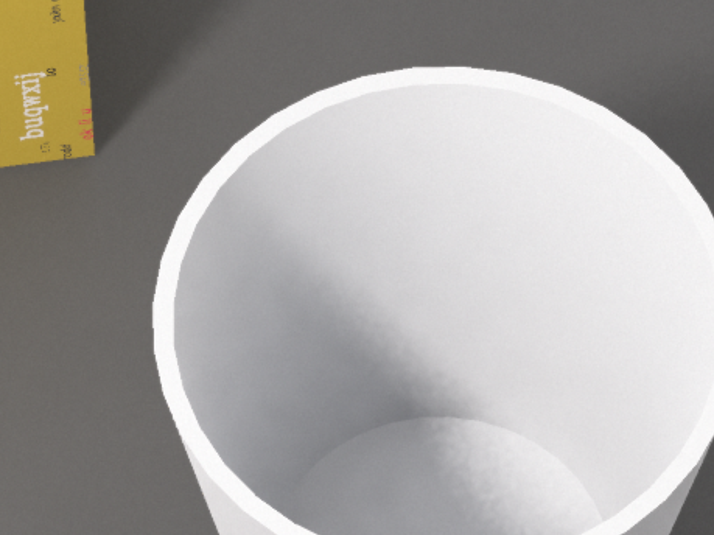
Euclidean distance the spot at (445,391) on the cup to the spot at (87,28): 9.8 centimeters.
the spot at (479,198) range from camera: 101 centimeters.
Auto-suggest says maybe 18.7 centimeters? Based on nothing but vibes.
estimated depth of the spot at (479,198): 101 centimeters.
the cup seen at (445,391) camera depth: 105.1 centimeters.
